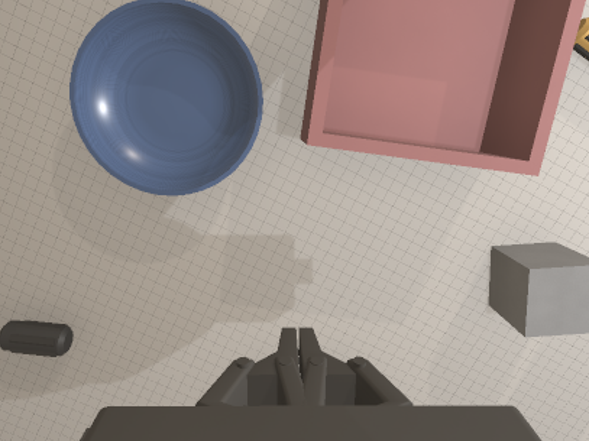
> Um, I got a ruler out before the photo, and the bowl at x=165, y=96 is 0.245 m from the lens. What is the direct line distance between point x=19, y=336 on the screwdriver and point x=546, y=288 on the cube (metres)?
0.322 m.
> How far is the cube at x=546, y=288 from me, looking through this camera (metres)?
0.246 m.
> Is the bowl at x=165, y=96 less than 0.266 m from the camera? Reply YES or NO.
YES.
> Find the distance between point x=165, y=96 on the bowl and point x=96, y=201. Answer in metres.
0.082 m.
